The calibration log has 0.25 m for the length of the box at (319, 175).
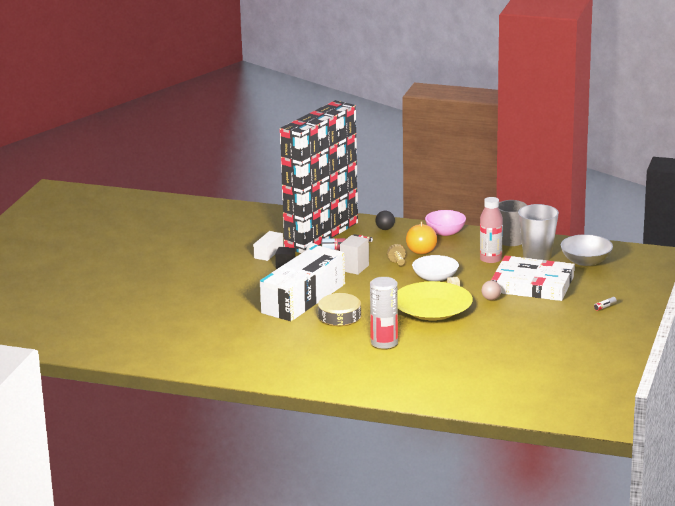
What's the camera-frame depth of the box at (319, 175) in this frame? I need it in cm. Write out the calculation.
Real span: about 25.0 cm (your figure)
Edge pixels: (317, 109), (320, 244)
Span in pixels = sqrt((320 - 317)^2 + (244 - 109)^2) = 135 px
Focal length: about 1900 px
Distance = focal length * real span / span in pixels = 1900 * 25.0 / 135 = 351.9 cm
